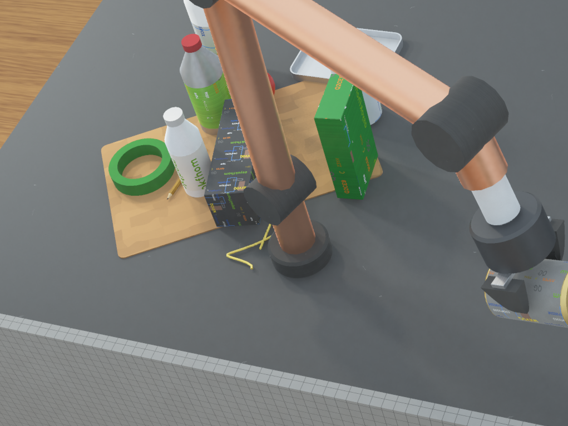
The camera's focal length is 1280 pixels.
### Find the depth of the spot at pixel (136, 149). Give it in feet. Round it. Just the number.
7

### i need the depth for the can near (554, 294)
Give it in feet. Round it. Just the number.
5

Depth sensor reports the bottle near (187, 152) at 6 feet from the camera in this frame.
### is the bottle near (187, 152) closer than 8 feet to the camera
Yes

